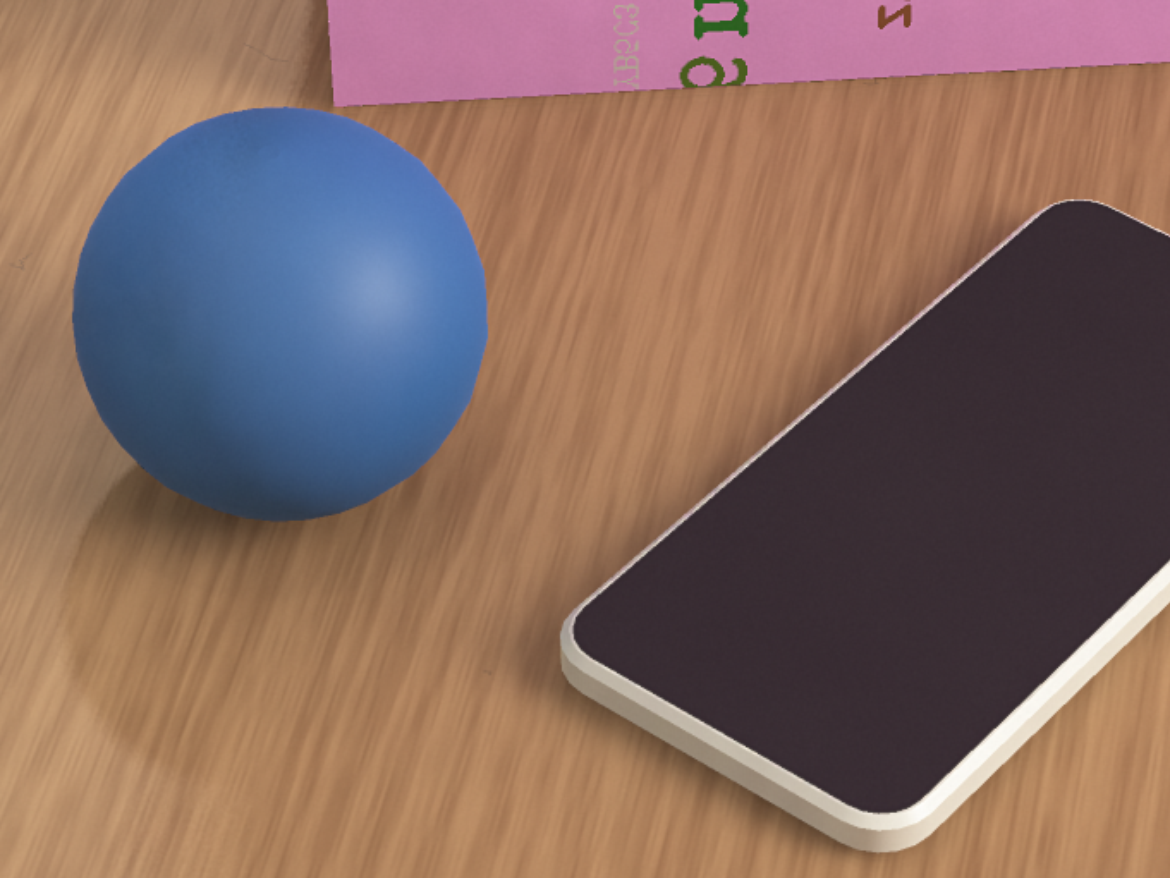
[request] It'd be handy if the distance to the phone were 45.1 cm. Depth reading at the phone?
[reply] Approx. 75.5 cm.
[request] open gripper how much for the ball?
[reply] Approx. 6.5 cm.
